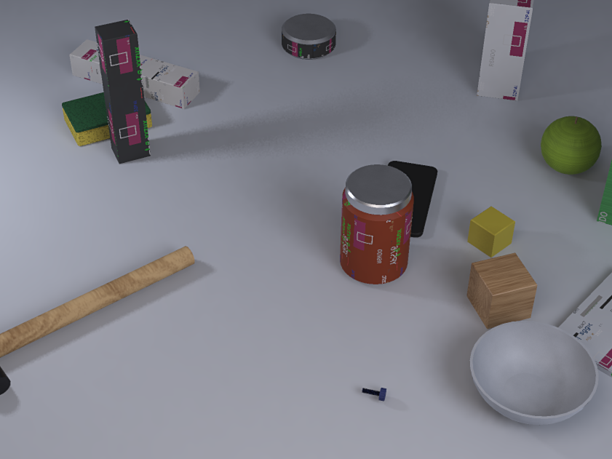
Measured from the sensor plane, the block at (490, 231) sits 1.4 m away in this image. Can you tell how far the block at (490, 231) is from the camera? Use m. 1.4 m
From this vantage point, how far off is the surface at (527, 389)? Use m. around 1.26 m
